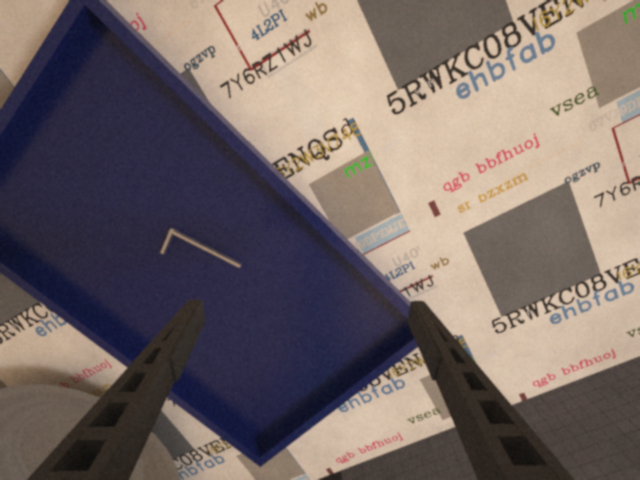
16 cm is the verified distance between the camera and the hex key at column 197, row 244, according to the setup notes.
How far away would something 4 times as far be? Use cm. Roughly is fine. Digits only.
64
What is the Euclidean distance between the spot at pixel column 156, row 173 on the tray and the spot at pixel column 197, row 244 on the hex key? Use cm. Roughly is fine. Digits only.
4
